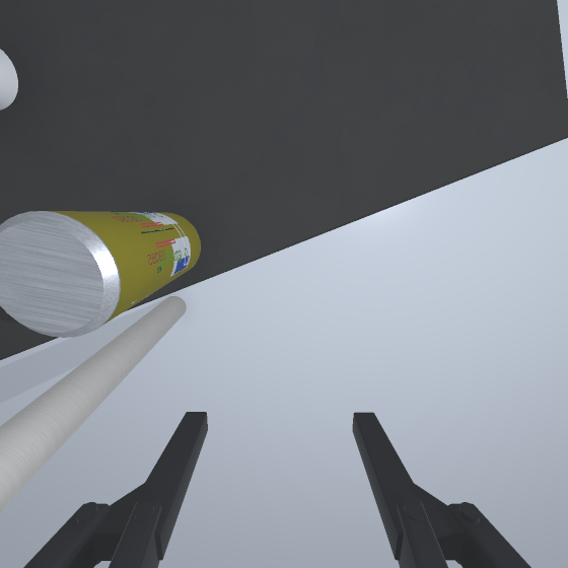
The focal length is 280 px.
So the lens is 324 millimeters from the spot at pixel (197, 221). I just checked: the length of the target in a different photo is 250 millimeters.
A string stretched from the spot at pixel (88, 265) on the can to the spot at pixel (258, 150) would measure 224 millimeters.
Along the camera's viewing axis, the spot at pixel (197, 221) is 324 millimeters out.
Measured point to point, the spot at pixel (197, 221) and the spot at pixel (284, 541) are 2491 millimeters apart.
